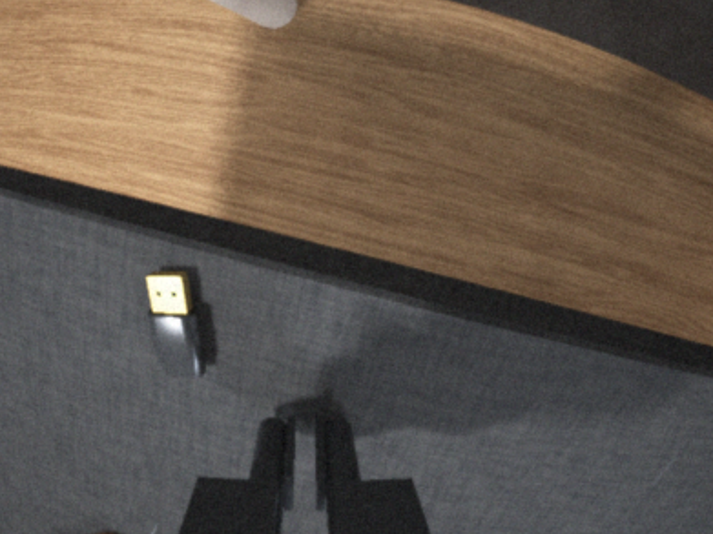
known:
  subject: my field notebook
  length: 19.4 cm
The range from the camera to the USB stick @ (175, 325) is 13.6 cm.
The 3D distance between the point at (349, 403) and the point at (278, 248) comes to 5.5 cm.
